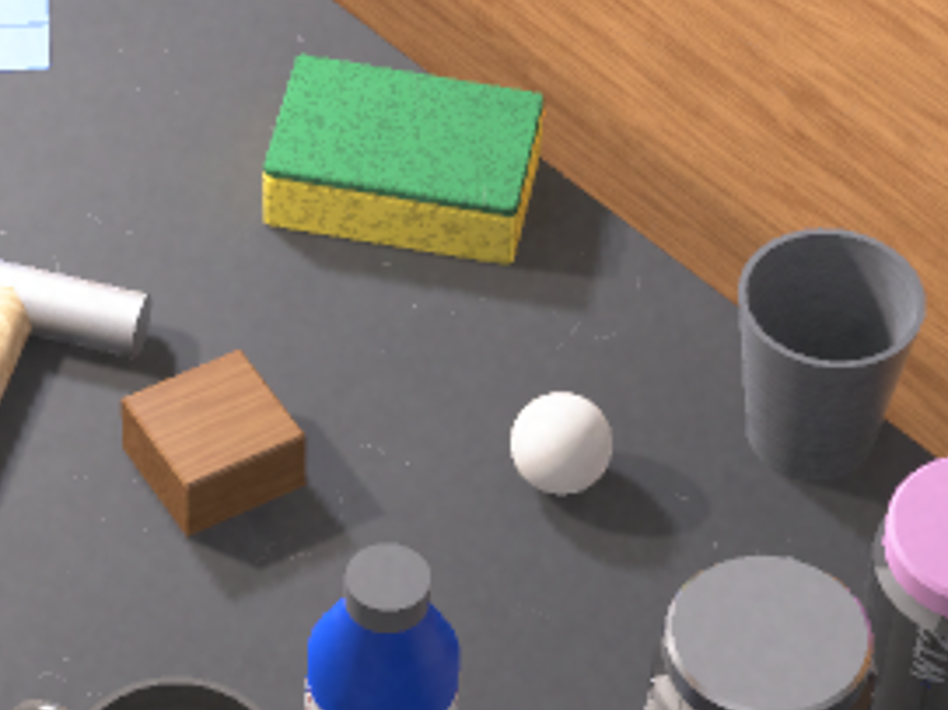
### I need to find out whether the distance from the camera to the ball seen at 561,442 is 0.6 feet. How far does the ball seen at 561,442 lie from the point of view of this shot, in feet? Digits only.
5.9

